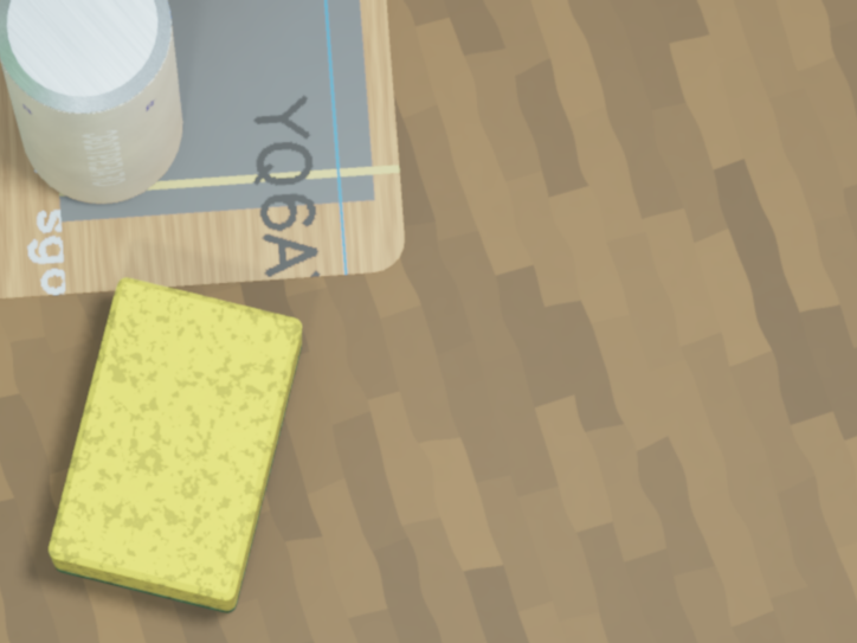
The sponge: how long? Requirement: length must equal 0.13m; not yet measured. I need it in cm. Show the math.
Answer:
Distance ~ 140.7 cm
Edges: (139, 591), (212, 299)
Size in the image = sqrt((212 - 139)**2 + (591 - 299)**2) = 301 px
Focal length ~ 4420 px
True size = distance * size in the image / focal length = 140.7 * 301 / 4420 = 9.6 cm
